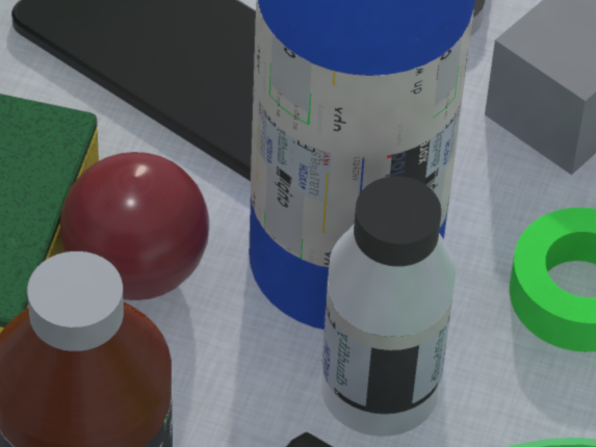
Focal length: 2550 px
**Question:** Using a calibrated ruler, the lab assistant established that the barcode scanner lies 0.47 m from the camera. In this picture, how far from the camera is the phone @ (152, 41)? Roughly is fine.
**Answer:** 1.06 m

